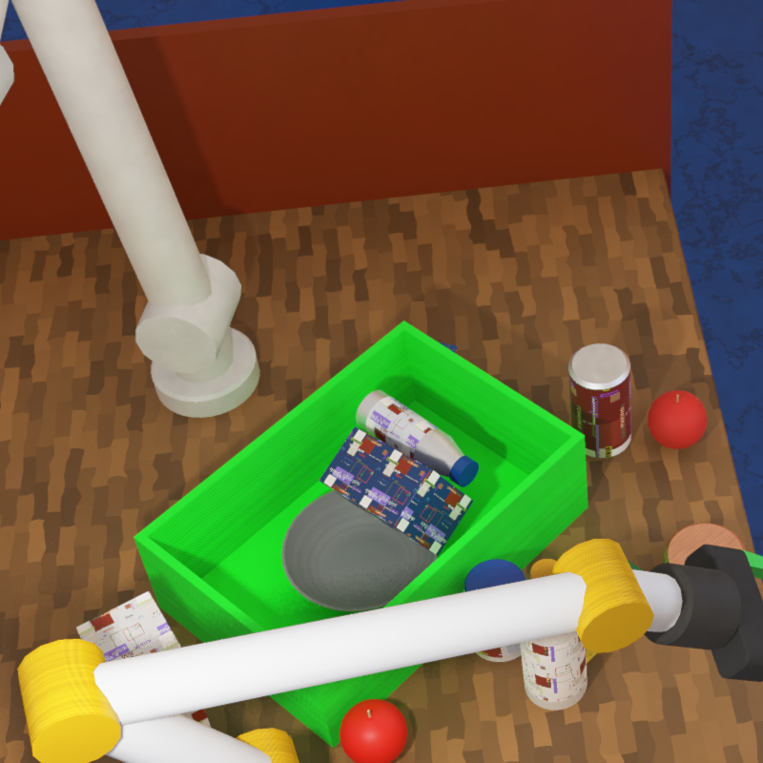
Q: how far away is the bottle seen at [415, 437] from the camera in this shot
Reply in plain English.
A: Looks like 1.79m.
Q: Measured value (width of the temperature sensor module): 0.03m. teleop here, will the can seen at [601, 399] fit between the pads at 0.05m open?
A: No
